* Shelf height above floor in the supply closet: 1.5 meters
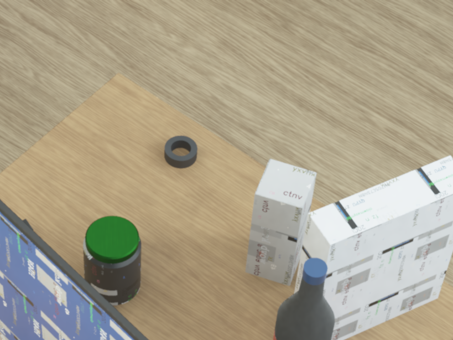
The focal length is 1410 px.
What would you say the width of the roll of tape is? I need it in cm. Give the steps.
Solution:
Distance from the camera ≈ 222.3 cm
Endpoints: (164, 152), (197, 152)
Span in pixels = 197 − 164 = 33 px
True span = distance from the camera × span in pixels ÷ focal length = 222.3 × 33 ÷ 1410 = 5.2 cm
